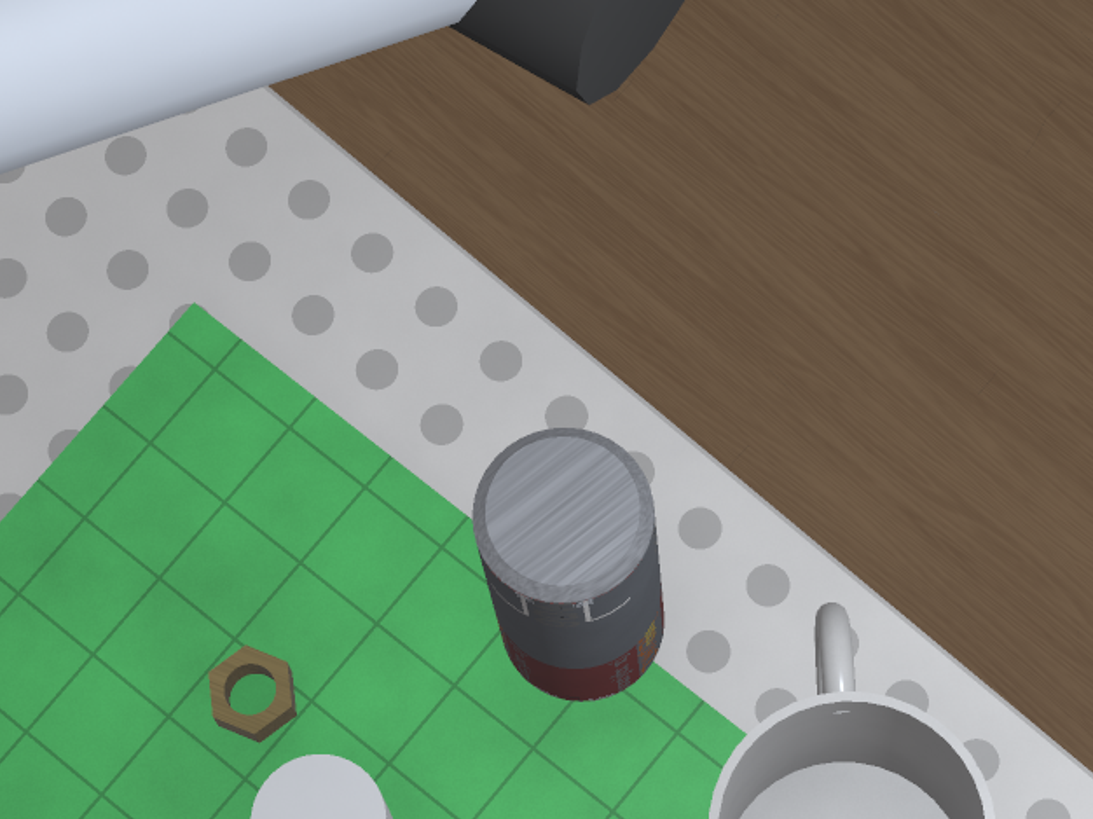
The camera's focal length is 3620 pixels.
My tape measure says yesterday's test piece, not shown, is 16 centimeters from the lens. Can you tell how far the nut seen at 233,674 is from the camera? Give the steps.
Real size ≈ 2.9 cm
Endpoints: (217, 720), (289, 666)
Apparent size = √((289 − 217)² + (720 − 666)²) = 90 px
Depth = focal length × real size / apparent size = 3620 × 2.9 / 90 = 116.6 cm
